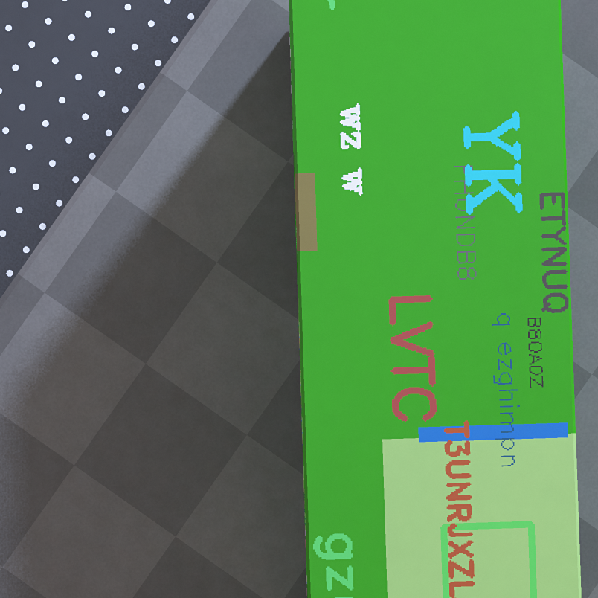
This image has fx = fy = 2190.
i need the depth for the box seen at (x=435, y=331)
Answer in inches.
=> 22.6in
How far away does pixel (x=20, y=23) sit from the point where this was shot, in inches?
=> 49.9in
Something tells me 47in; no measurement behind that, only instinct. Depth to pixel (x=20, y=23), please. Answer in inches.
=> 49.9in
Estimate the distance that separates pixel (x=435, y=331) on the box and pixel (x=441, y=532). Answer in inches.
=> 2.1in
